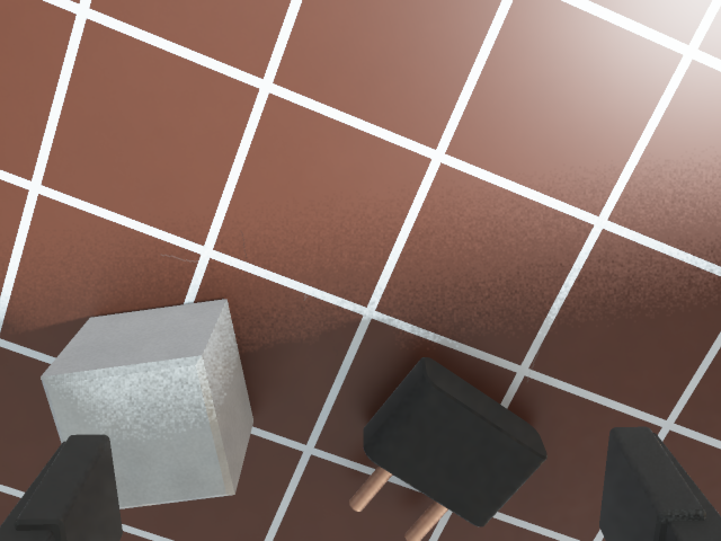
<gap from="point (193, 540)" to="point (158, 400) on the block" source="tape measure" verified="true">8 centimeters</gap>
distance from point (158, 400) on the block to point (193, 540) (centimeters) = 8
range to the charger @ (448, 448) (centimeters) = 21
